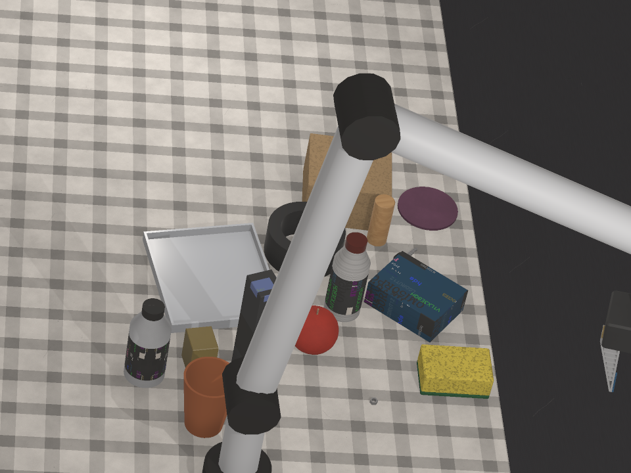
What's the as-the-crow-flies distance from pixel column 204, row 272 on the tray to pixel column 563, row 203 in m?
That's roughly 0.78 m.
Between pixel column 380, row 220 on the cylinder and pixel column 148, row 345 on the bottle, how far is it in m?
My estimate is 0.46 m.
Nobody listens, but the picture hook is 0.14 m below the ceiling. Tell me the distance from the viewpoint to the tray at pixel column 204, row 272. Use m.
Maybe 3.45 m.
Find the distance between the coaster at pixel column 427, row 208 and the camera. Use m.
Approximately 3.62 m.
